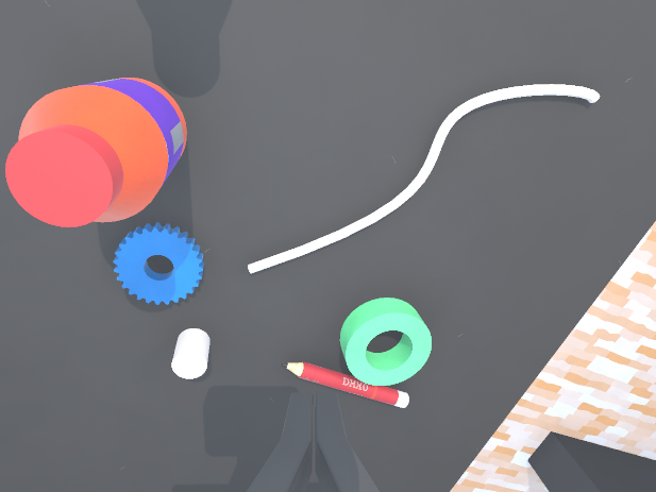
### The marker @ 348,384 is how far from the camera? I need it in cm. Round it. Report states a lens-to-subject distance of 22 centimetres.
22

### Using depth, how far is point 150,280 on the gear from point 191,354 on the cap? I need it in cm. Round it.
4

